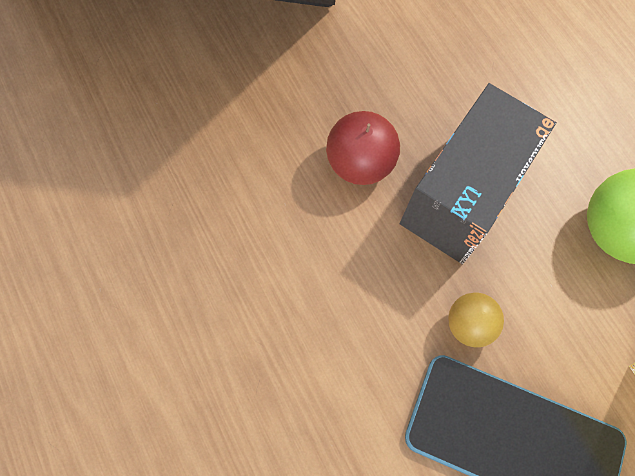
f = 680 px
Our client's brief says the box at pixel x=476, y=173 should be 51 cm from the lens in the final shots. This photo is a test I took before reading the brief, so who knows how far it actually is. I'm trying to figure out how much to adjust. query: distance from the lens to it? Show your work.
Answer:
True size ≈ 6.3 cm
Endpoints: (441, 151), (511, 194)
Apparent size = √((511 - 441)² + (194 - 151)²) = 82 px
Depth = focal length × true size / apparent size = 680 × 6.3 / 82 = 52.2 cm
